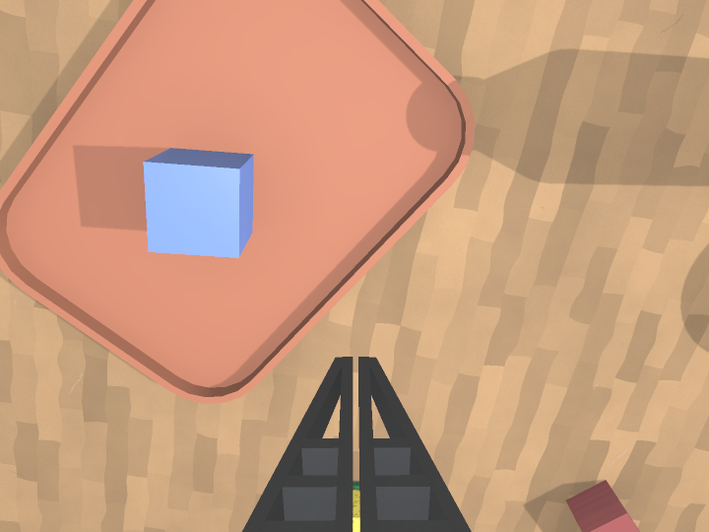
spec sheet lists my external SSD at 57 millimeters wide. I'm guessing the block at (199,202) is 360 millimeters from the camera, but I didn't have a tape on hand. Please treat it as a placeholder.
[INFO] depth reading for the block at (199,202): 221 millimeters.
